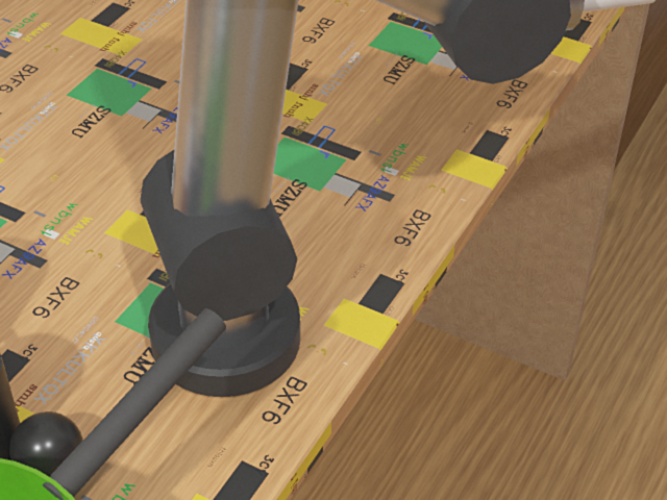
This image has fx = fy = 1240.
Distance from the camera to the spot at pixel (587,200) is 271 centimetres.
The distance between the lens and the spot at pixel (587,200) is 271 centimetres.
